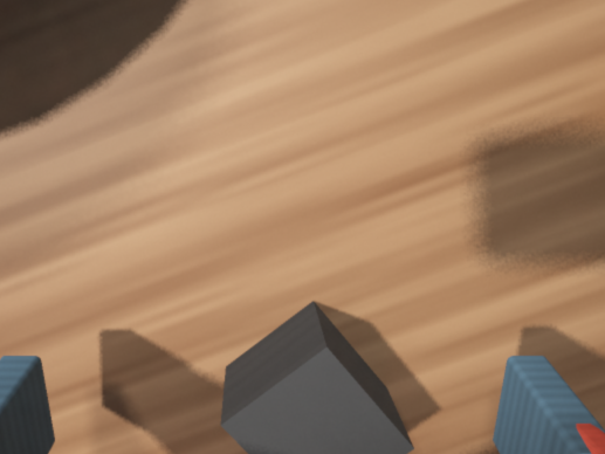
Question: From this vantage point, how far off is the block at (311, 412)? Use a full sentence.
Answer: The z-distance from the camera to the block at (311, 412) is 11 centimetres.

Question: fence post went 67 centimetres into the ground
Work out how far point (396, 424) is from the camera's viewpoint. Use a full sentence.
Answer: The camera sees point (396, 424) at a depth of 11 centimetres.

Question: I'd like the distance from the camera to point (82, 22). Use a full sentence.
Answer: The distance from the camera to point (82, 22) is 11 centimetres.

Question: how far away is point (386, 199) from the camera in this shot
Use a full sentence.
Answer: The camera is separated from point (386, 199) by 12 centimetres.

